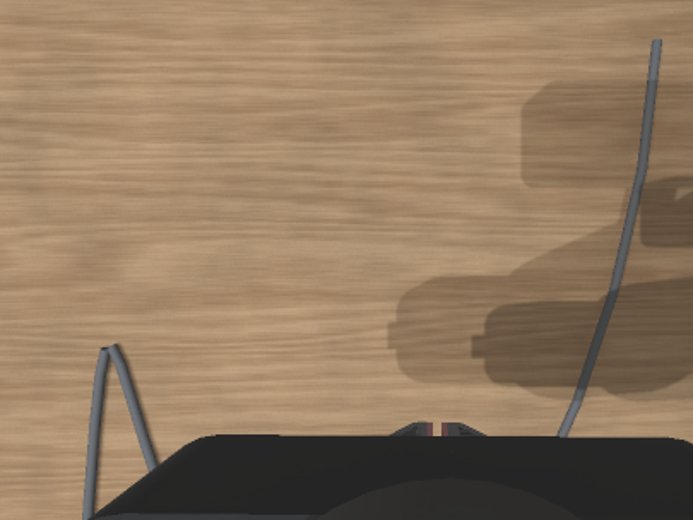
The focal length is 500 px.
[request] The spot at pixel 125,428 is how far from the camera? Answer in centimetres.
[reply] approximately 26.7 cm
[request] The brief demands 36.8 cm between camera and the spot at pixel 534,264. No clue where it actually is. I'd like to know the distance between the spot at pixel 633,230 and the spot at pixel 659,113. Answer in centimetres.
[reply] approximately 5.8 cm
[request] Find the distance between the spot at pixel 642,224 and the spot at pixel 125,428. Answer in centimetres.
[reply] approximately 27.4 cm
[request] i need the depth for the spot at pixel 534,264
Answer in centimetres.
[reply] approximately 23.6 cm
